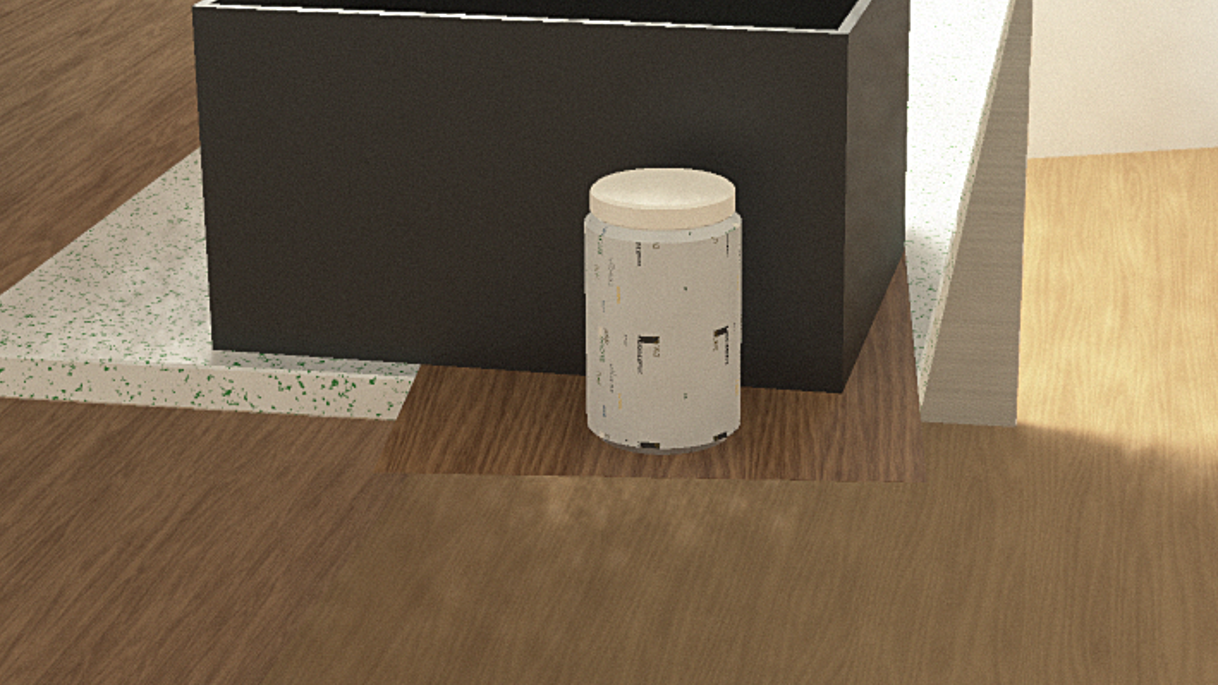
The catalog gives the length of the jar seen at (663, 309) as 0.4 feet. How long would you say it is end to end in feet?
0.4 feet
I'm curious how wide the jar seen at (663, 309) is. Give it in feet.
0.2 feet
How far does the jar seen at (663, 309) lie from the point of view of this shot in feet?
3.6 feet
